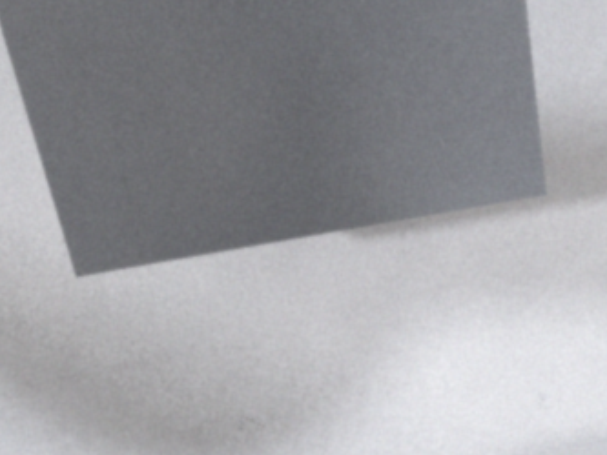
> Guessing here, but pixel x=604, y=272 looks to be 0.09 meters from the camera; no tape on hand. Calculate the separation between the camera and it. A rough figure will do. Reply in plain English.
Close to 0.1 meters.
